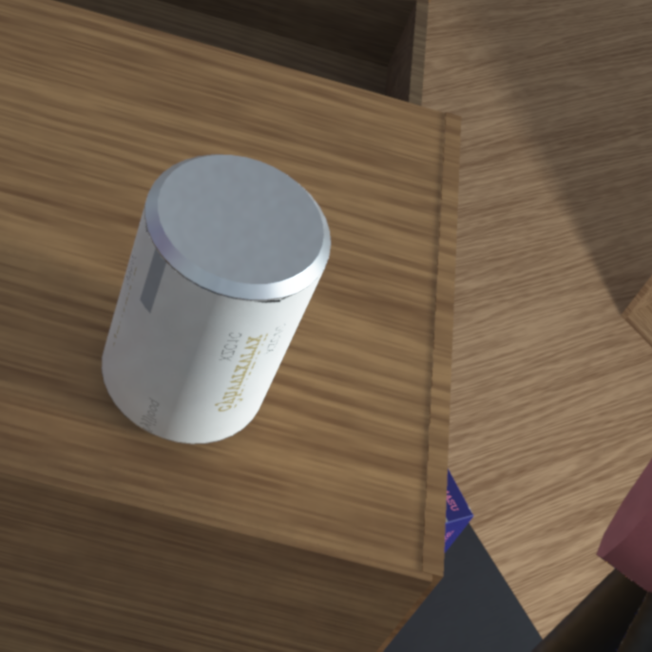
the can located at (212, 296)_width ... 7.1 cm
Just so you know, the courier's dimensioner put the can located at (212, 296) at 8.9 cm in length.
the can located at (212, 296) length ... 8.9 cm
